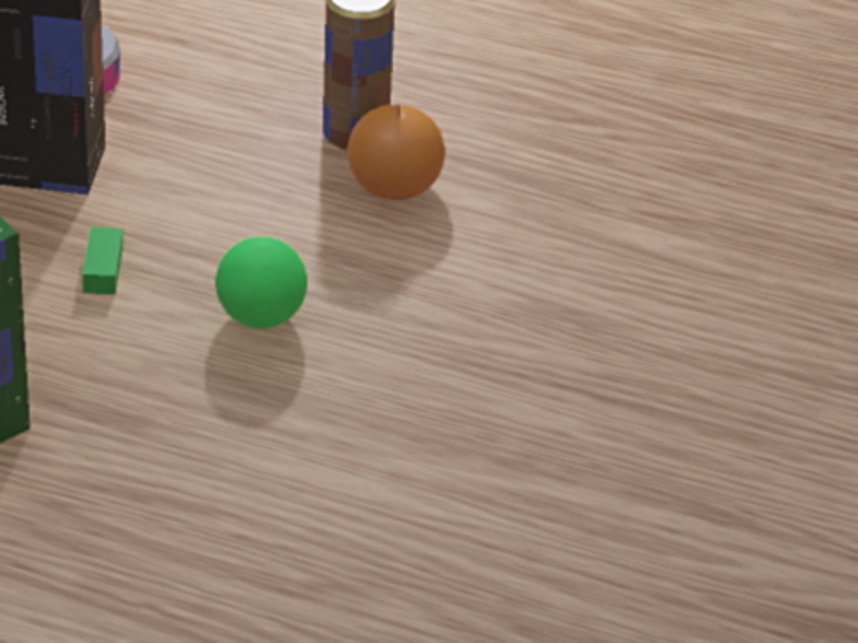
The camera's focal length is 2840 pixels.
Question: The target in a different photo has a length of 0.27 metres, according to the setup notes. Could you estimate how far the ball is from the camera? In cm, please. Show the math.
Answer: True size ≈ 6.5 cm
Endpoints: (215, 282), (306, 282)
Size in the image = 306 − 215 = 91 px
Distance from the camera = focal length × true size / size in the image = 2840 × 6.5 / 91 = 202.9 cm
